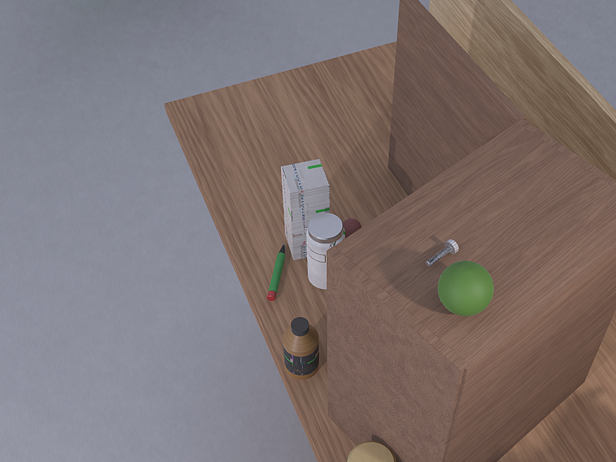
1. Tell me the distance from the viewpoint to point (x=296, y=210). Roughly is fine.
62 in
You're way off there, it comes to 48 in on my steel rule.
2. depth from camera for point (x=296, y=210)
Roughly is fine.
48 in
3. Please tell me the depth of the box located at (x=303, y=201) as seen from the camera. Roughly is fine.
48 in
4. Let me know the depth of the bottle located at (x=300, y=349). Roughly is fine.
44 in
